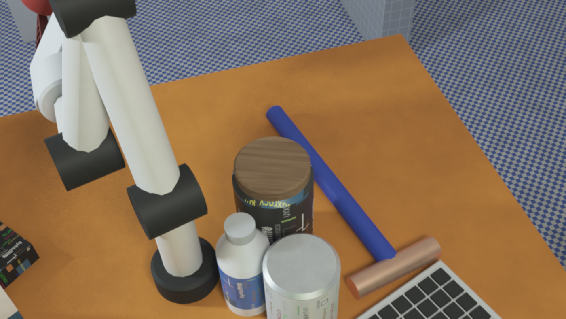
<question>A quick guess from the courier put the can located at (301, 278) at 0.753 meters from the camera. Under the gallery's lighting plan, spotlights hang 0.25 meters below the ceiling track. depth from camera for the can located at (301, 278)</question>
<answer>I'd say 0.576 meters.</answer>
